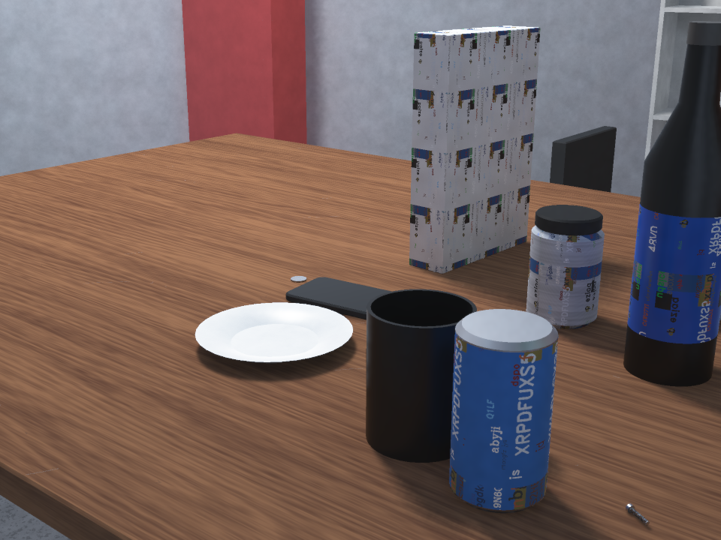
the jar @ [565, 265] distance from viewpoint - 88.2 cm
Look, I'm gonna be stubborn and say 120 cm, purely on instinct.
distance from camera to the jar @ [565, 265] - 88.2 cm
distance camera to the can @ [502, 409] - 57.4 cm
